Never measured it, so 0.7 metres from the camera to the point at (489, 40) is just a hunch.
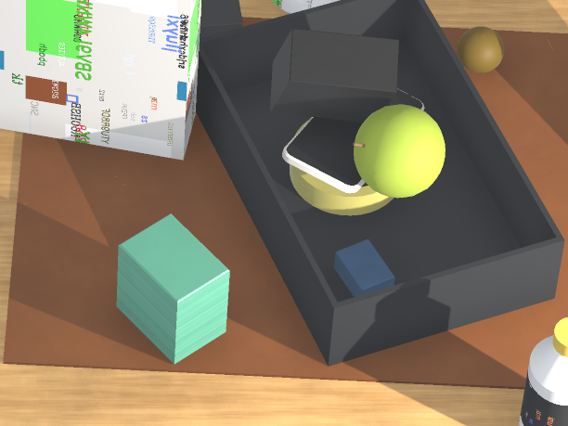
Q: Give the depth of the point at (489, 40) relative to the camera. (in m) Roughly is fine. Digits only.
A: 3.2
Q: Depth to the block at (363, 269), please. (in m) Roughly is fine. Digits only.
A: 3
